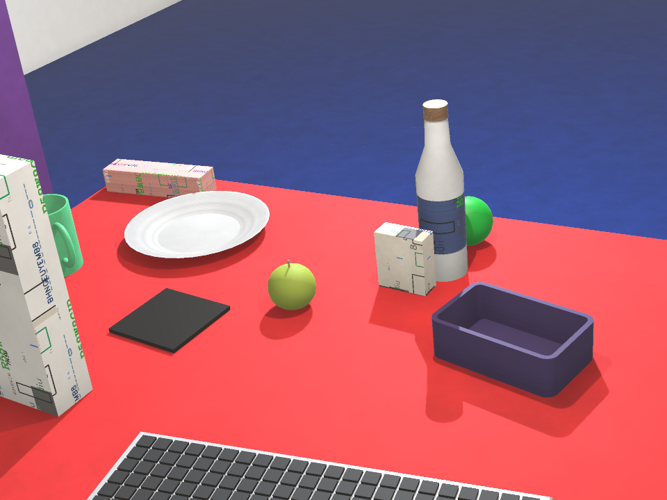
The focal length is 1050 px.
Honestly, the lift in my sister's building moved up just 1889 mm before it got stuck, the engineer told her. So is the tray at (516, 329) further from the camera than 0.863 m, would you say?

yes

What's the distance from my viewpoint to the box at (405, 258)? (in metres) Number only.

1.306

